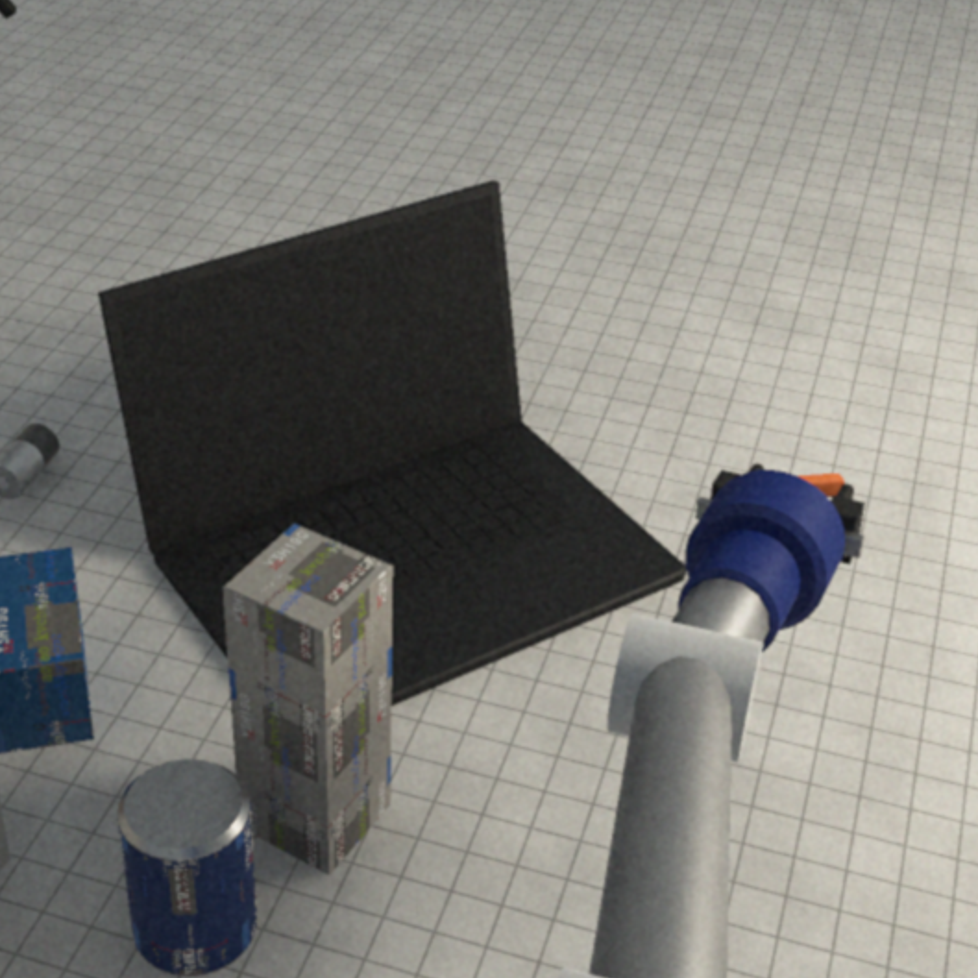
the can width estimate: 7 centimetres
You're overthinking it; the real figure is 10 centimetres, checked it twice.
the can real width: 10 centimetres
